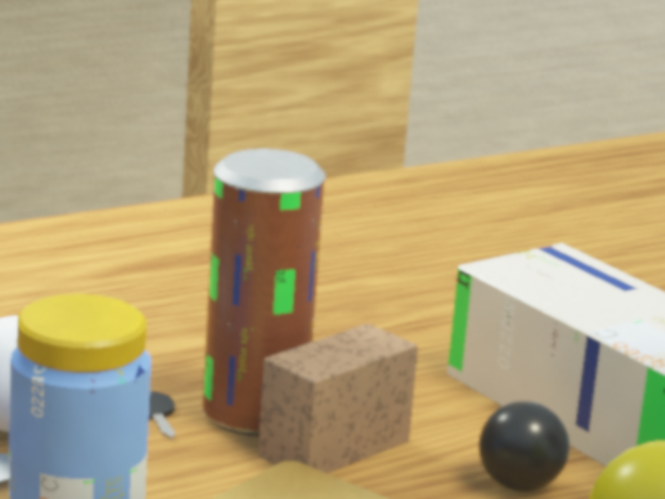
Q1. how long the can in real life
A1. Approximately 139 mm

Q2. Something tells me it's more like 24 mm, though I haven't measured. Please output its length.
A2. Approximately 139 mm

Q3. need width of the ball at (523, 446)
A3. Approximately 42 mm

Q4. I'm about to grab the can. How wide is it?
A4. Approximately 52 mm

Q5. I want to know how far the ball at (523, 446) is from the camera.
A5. Approximately 1006 mm

